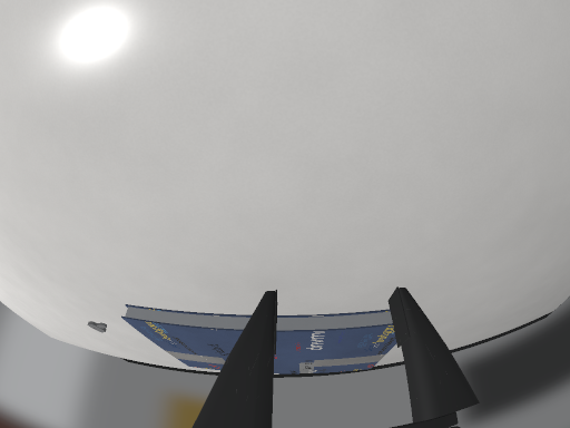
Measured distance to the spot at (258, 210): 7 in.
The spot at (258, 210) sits 7 in from the camera.
